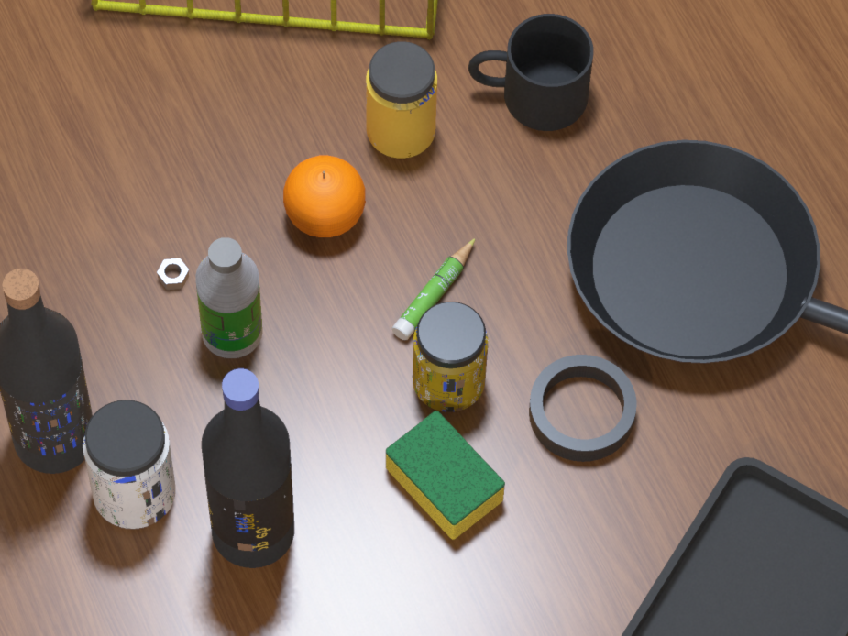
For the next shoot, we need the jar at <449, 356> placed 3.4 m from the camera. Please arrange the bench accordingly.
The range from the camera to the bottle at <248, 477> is 2.5 m.
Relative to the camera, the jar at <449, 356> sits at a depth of 2.7 m.
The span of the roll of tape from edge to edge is 0.1 m.
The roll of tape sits 2.8 m from the camera.
